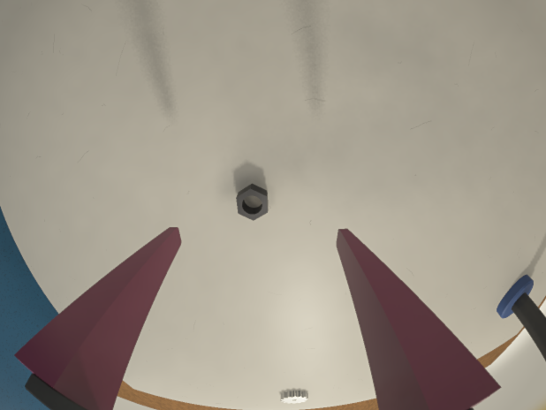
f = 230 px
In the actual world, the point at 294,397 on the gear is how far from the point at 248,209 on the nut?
13.9 inches

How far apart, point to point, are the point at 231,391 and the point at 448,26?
21.5 inches

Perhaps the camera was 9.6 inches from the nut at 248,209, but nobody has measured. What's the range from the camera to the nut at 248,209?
5.9 inches

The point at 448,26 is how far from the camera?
3.6 inches

